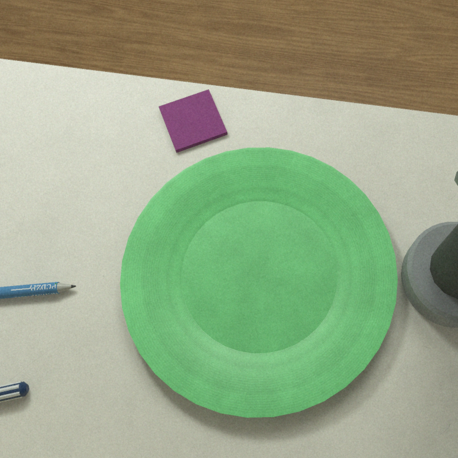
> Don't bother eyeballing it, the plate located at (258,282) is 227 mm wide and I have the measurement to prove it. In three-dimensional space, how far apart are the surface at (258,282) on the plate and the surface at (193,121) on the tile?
167 mm
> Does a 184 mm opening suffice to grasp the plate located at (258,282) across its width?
No
